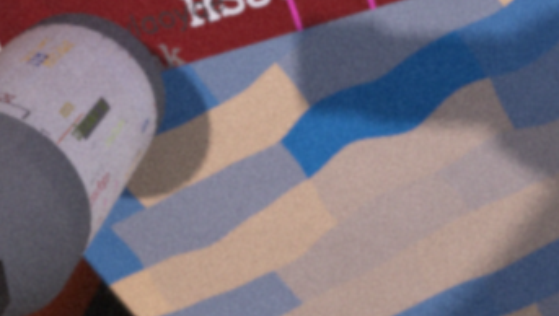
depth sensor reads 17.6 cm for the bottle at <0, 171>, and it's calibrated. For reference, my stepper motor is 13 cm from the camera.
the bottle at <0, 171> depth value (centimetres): 17.6
